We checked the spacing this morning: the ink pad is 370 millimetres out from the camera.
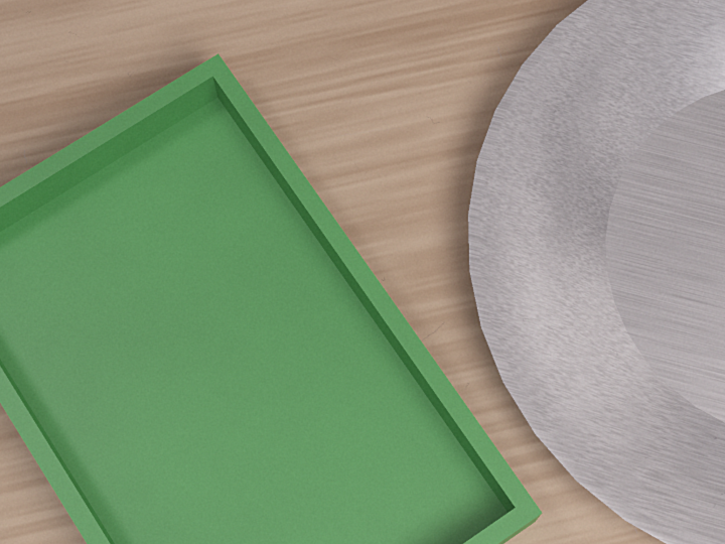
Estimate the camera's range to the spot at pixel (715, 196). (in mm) ~519 millimetres
